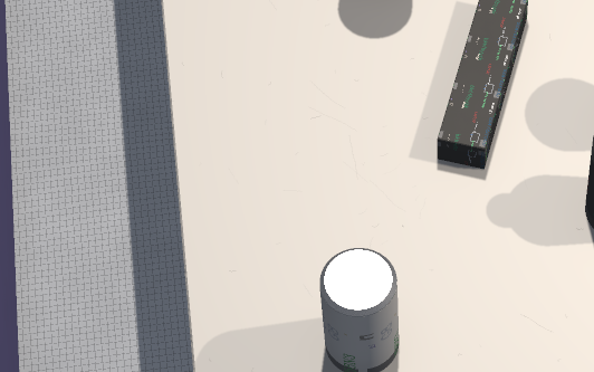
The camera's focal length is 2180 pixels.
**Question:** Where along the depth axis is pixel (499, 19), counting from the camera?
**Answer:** roughly 6.9 ft

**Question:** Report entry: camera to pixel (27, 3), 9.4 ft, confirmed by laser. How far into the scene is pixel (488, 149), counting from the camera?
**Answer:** roughly 6.2 ft

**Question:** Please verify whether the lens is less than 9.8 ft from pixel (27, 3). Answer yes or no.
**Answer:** yes

